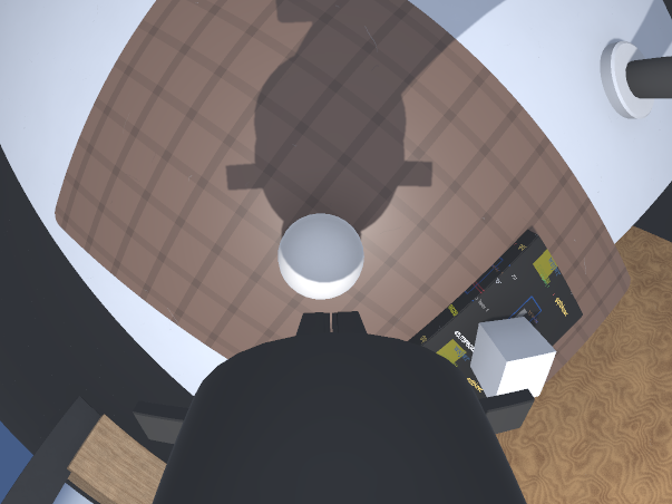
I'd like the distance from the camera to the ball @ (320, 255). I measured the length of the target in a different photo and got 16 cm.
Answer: approx. 21.1 cm
